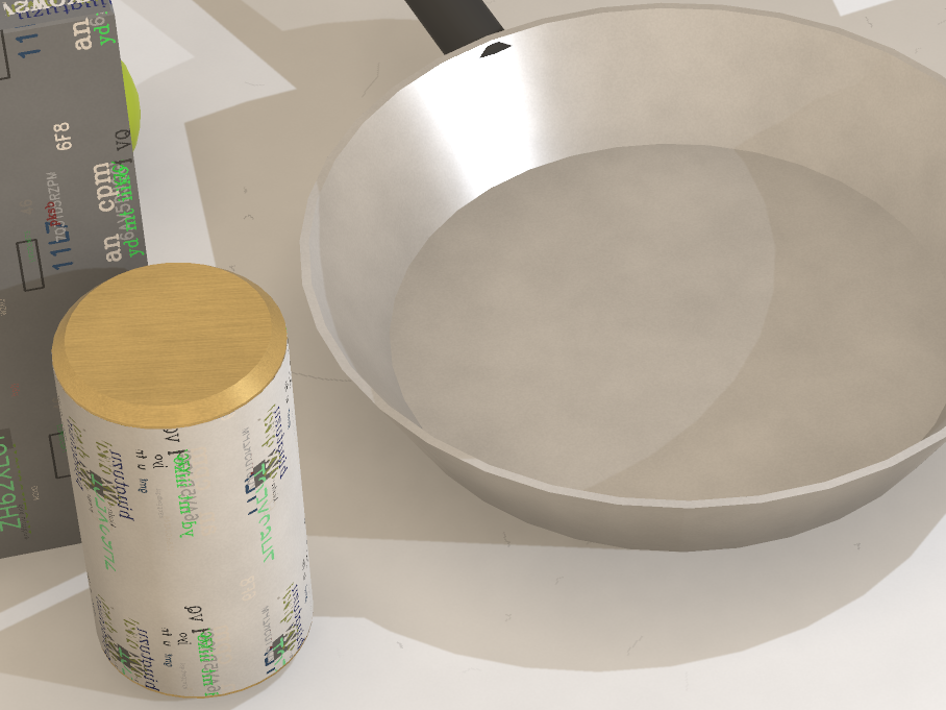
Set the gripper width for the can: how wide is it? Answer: 6.5 cm
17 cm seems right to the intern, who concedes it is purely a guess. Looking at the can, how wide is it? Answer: 6.5 cm
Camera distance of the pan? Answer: 108.3 cm
